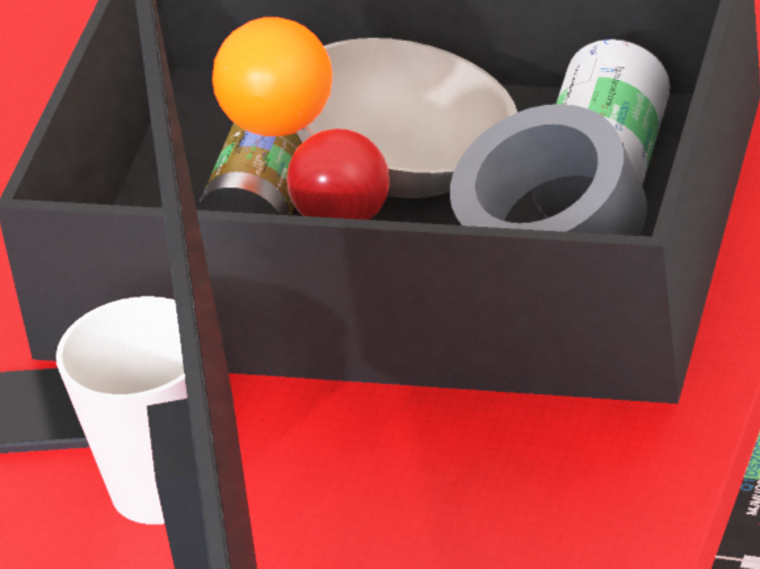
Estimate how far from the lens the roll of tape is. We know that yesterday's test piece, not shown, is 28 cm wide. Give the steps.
Actual size ~ 11.0 cm
Opposite edges: (458, 161), (634, 172)
Size in pixels = sqrt((634 - 458)**2 + (172 - 161)**2) = 176 px
Focal length ~ 3830 px
Depth = focal length * actual size / size in pixels = 3830 * 11.0 / 176 = 239.4 cm
